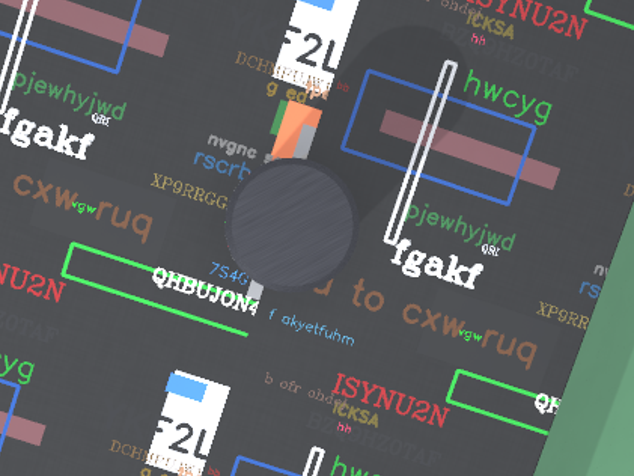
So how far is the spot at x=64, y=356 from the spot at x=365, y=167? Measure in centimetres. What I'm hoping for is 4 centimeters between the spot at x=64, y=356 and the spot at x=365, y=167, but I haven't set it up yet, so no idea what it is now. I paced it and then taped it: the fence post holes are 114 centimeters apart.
~25 centimeters

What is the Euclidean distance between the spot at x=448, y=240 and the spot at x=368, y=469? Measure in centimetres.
~17 centimeters

